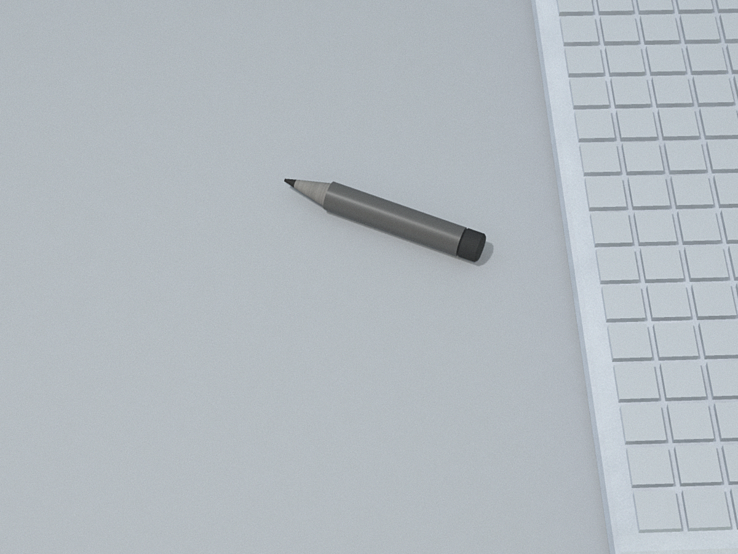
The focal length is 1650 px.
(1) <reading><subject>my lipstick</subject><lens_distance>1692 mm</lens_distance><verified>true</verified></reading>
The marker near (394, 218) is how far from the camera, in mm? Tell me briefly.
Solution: 711 mm.
